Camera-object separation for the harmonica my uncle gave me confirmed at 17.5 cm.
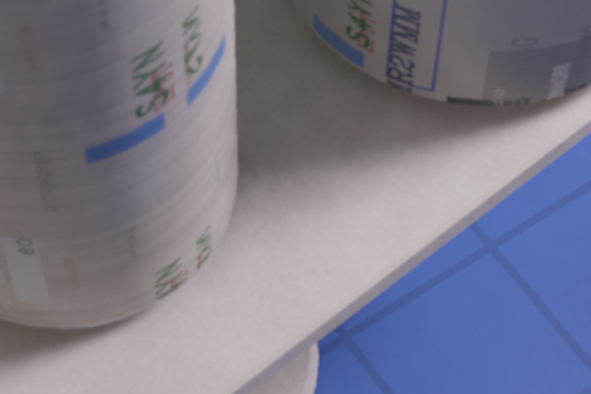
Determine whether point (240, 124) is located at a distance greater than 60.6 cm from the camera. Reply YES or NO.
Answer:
NO
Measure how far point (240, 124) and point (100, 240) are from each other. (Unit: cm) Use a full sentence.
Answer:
The segment joining point (240, 124) and point (100, 240) has a length of 6.3 cm.
